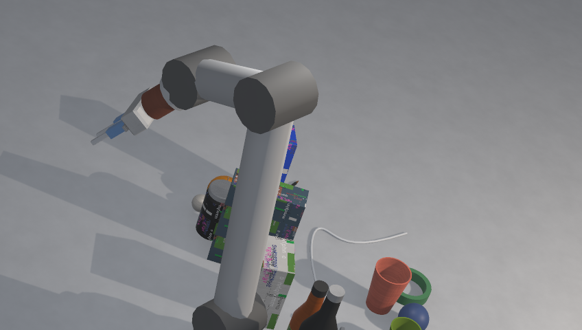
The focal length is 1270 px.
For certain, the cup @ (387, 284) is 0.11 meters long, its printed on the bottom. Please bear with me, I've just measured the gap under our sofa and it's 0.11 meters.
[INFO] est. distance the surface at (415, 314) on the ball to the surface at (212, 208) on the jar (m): 0.43
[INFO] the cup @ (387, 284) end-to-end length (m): 0.11
